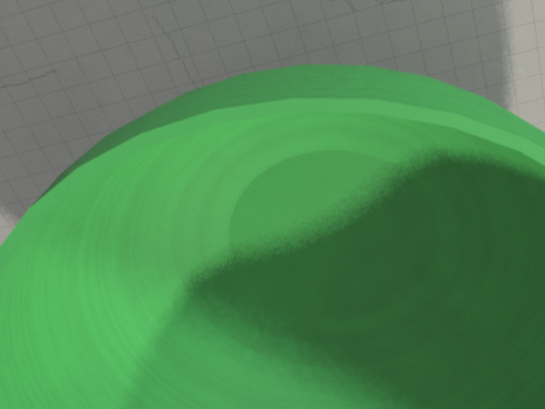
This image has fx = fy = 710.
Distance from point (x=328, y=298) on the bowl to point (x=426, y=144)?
7.4 centimetres
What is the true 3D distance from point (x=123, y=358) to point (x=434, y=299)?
11.1 centimetres
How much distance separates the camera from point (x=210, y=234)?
24.9 centimetres
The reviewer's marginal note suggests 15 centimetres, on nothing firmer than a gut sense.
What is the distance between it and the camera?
24.9 centimetres
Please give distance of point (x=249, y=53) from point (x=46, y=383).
11.5 centimetres
